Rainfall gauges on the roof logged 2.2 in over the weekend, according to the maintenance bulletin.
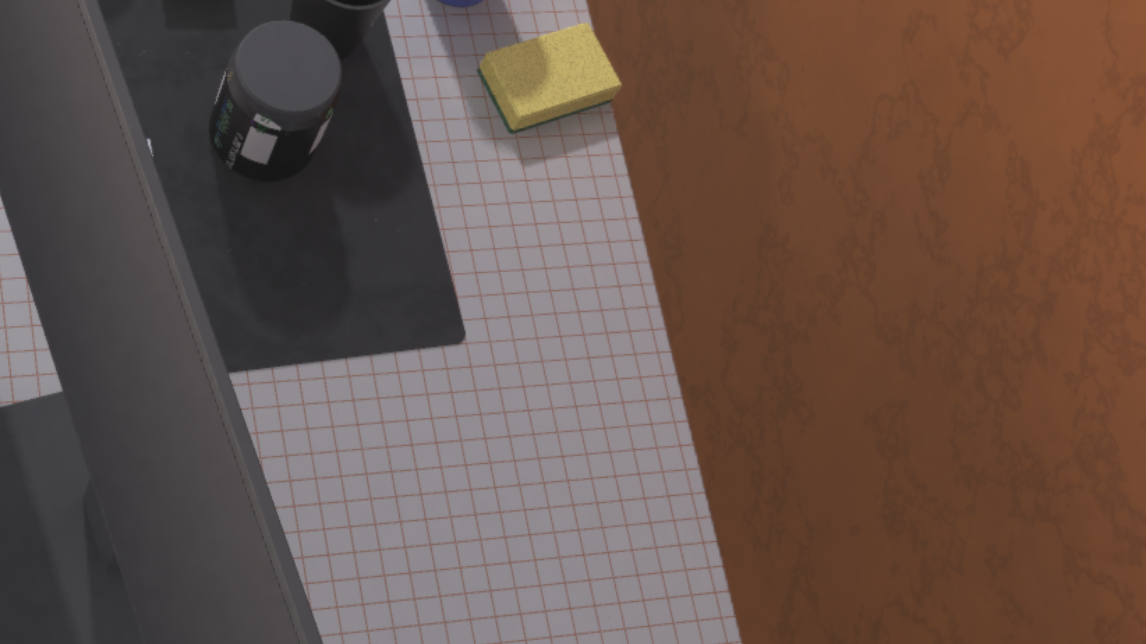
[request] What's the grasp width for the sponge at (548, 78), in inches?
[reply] 2.8
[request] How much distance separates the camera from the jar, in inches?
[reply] 55.1
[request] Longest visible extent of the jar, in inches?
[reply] 4.9
